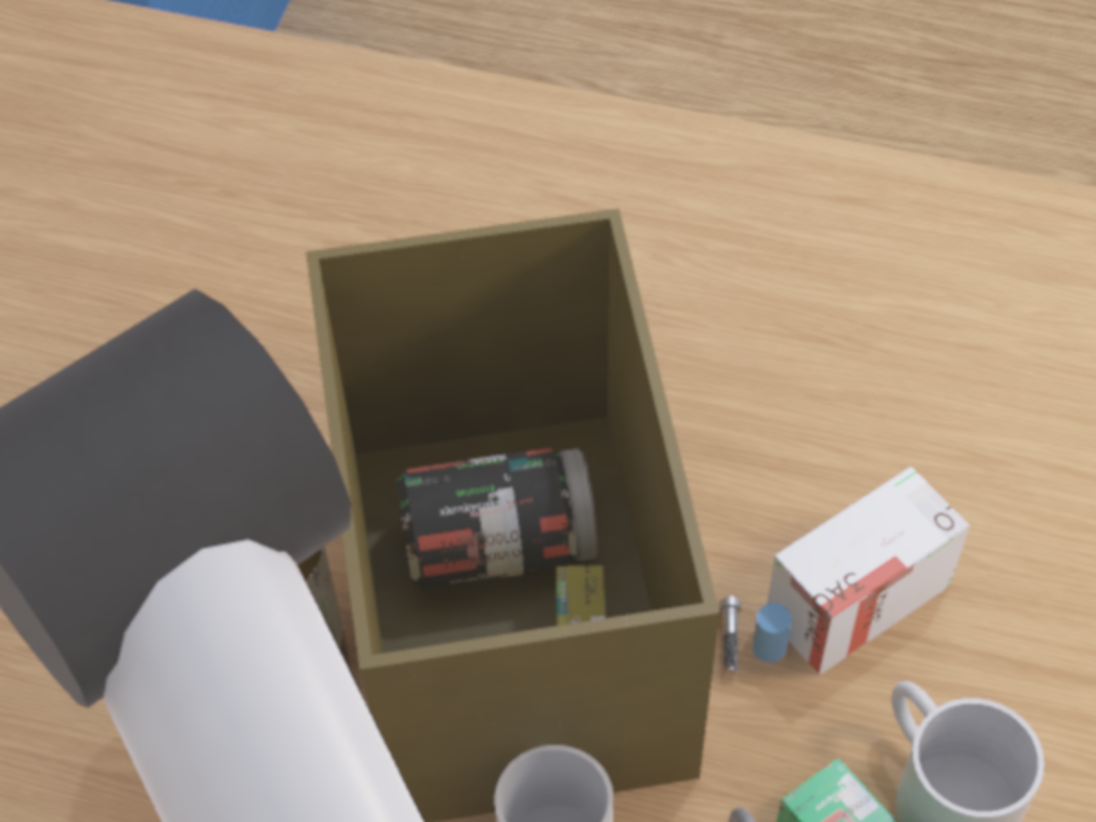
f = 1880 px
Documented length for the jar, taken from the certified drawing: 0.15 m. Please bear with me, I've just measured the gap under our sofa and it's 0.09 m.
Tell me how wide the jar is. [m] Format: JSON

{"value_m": 0.09}

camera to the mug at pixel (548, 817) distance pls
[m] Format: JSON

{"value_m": 1.44}

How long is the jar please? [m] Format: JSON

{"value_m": 0.15}

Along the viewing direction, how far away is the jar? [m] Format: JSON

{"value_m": 1.48}

